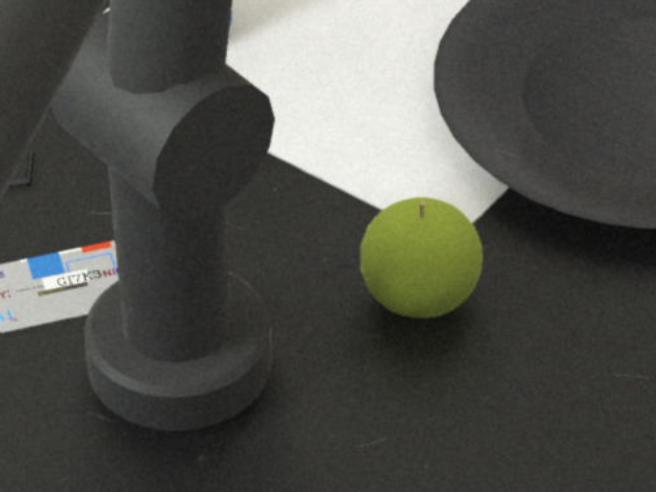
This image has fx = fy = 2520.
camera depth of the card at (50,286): 1.5 meters
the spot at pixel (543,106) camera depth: 1.6 meters
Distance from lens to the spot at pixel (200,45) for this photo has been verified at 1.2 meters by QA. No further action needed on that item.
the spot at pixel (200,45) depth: 1.2 meters
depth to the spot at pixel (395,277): 1.4 meters
